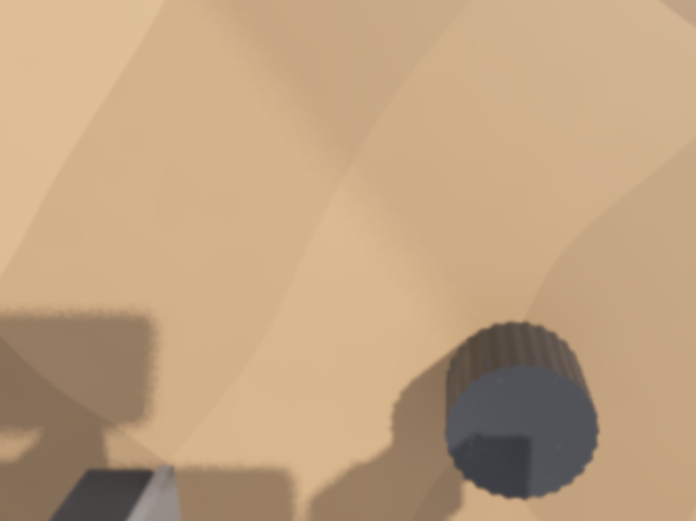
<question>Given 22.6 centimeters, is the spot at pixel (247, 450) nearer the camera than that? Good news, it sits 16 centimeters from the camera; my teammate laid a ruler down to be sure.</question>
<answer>Yep.</answer>
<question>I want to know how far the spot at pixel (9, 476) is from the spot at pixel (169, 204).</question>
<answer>I get 6.8 centimeters.</answer>
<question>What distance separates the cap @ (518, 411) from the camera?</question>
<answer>Depth: 13 centimeters.</answer>
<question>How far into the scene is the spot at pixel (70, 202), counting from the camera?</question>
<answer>Depth: 14.9 centimeters.</answer>
